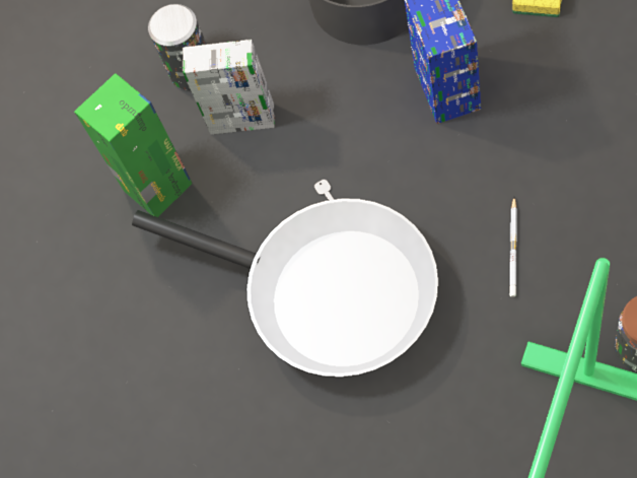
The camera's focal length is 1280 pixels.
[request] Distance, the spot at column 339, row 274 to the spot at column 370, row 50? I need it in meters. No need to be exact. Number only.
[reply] 0.3
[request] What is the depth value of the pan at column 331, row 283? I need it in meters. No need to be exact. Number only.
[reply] 1.6
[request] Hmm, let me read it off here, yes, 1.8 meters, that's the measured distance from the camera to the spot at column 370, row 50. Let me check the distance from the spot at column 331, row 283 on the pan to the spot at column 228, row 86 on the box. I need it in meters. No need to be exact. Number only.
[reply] 0.3
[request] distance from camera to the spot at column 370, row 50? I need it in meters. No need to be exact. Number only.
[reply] 1.8
